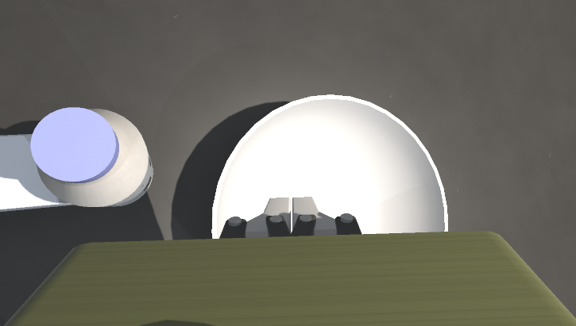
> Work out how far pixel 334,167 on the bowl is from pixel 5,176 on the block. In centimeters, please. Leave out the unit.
23.1
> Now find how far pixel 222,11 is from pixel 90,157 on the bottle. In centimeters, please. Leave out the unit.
21.9
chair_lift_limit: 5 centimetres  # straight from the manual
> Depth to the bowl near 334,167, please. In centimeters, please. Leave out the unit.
35.2
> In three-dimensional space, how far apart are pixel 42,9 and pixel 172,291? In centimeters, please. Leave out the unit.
29.9
